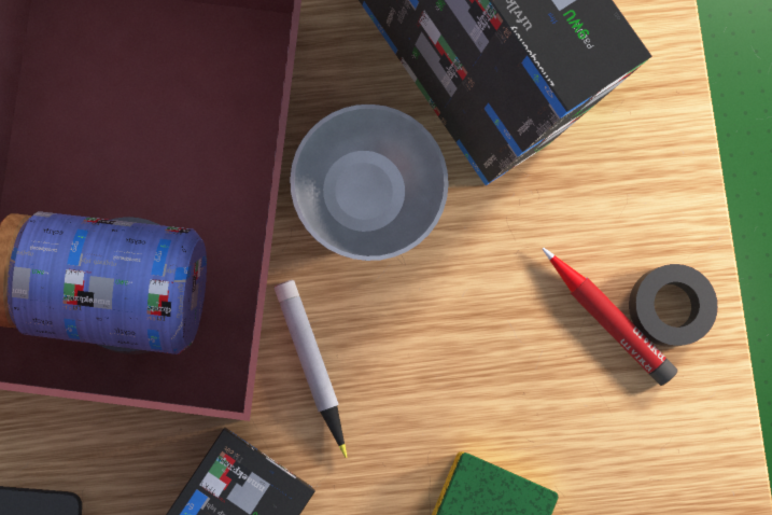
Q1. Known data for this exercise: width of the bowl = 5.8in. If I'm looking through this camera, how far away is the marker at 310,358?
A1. 53.2in

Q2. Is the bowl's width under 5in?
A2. no

